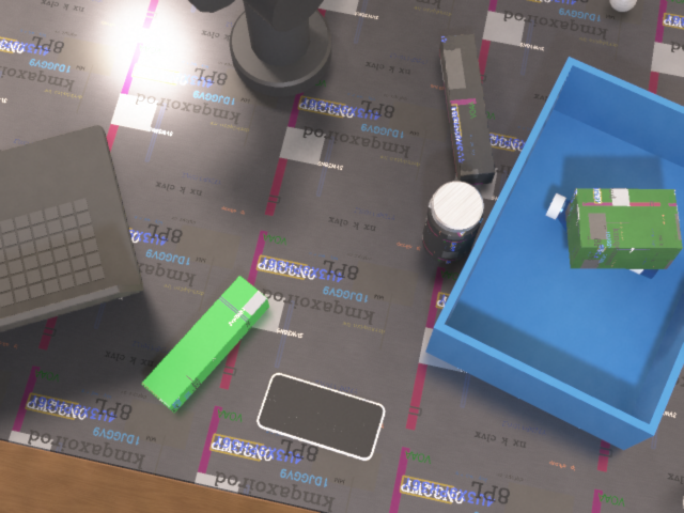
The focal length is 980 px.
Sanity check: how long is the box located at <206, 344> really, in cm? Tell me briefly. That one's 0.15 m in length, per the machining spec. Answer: The span of the box located at <206, 344> along its longest direction is 15 centimeters.
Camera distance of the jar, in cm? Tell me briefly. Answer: Measured from the camera, the jar is 97.1 centimeters away.
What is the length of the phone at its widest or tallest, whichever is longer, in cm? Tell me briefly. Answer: Along its longest axis, the phone measures 12.4 centimeters.
